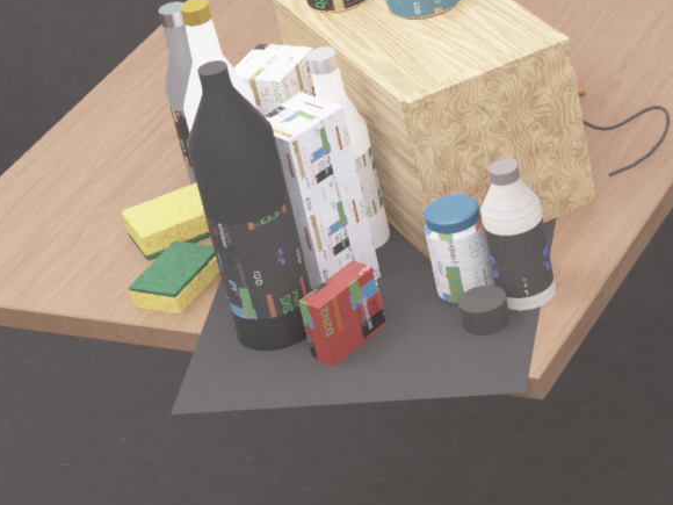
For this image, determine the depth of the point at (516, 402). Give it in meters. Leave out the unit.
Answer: 3.83
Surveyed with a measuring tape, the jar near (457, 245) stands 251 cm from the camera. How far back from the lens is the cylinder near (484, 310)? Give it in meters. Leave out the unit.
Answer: 2.49
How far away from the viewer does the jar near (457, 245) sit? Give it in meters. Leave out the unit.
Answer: 2.51
